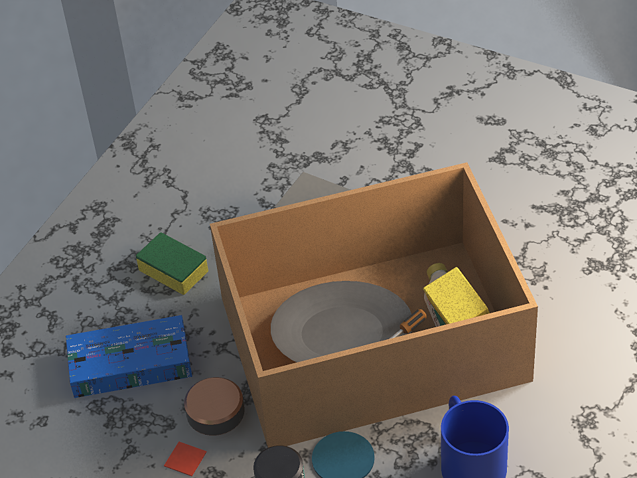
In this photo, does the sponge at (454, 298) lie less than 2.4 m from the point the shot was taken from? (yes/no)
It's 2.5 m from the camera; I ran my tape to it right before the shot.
no

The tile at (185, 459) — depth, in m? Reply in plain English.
That's 2.5 m.

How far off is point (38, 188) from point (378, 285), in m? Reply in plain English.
It comes to 1.8 m.

